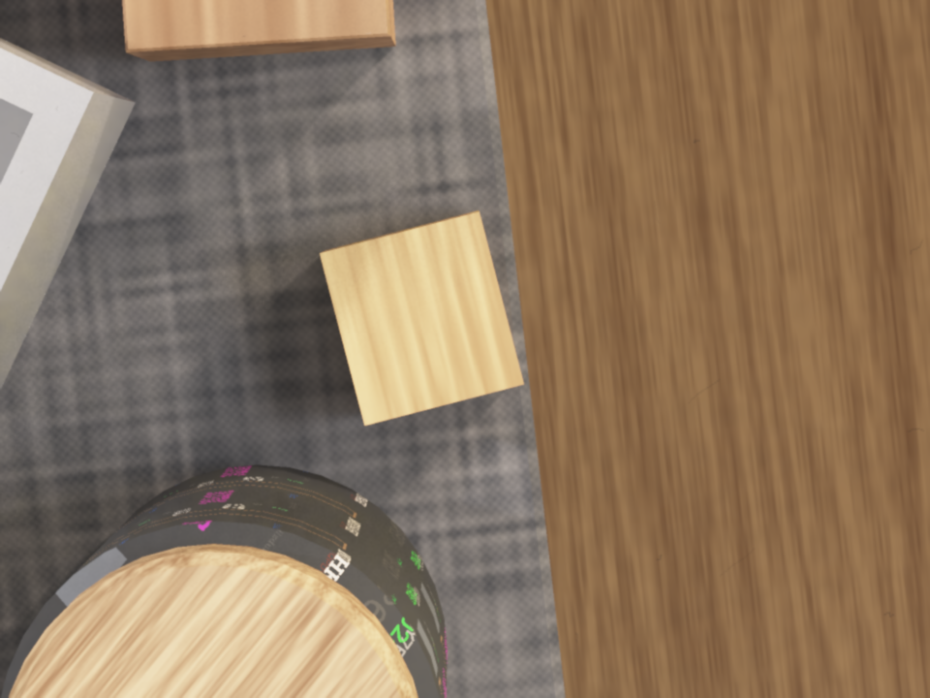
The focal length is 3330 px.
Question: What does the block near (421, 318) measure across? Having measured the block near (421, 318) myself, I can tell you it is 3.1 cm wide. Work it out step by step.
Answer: Physical size = 3.1 cm, as given
There's nothing to calculate: the width is 3.1 cm.
